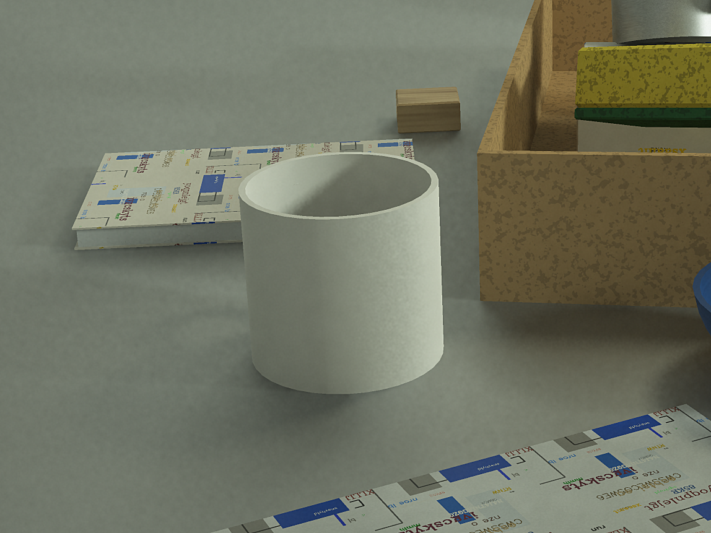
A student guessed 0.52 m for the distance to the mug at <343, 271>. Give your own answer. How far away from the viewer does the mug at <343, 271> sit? I'd estimate 0.668 m.
